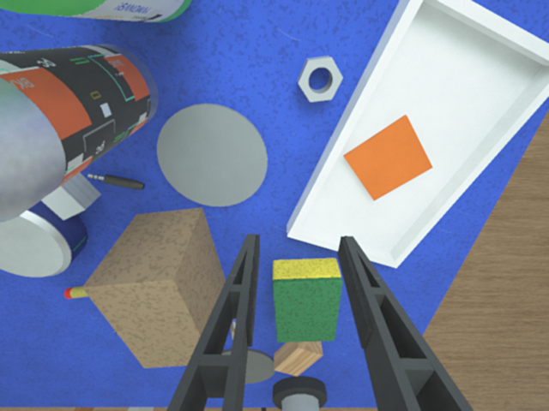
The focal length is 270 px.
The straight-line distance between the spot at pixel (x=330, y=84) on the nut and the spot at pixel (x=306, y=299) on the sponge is 20 cm.
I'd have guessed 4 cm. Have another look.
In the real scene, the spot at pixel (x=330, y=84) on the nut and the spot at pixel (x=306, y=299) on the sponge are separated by 20 cm, point to point.
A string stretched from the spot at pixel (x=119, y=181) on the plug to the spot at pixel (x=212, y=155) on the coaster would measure 8 cm.
